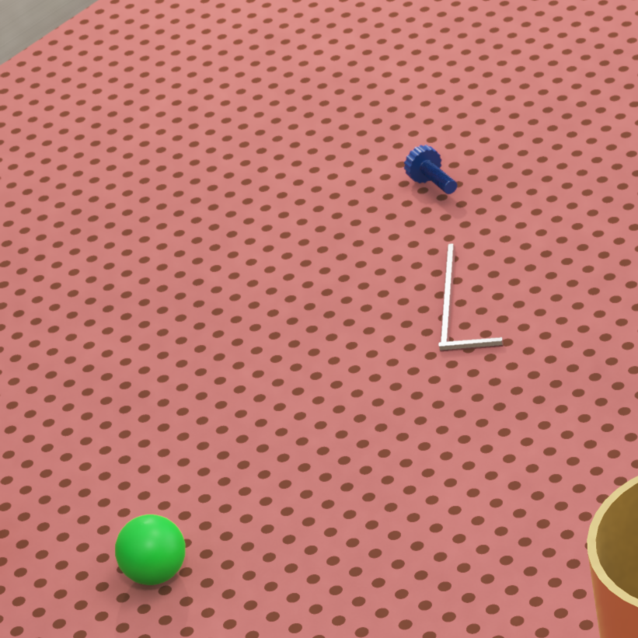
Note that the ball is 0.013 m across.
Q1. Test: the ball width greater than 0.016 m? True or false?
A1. false

